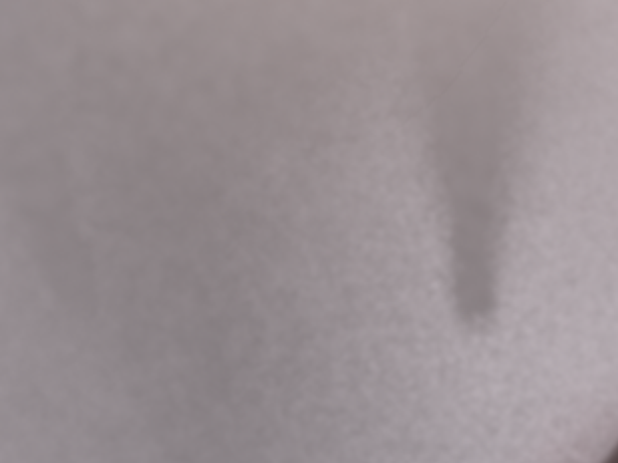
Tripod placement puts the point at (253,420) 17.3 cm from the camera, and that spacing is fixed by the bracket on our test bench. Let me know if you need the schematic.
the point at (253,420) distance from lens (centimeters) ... 17.3
